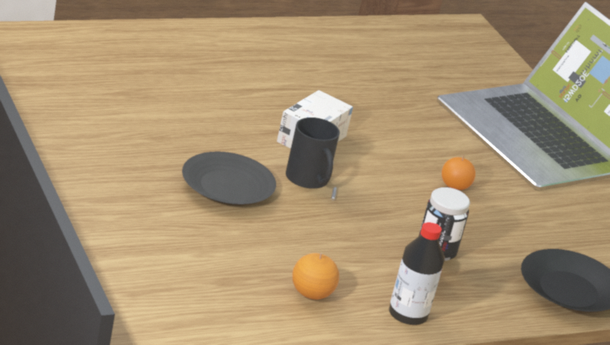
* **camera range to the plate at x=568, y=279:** 3.01 m.
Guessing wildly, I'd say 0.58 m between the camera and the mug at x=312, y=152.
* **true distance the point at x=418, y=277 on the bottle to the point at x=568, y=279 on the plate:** 0.37 m.
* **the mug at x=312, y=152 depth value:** 3.07 m.
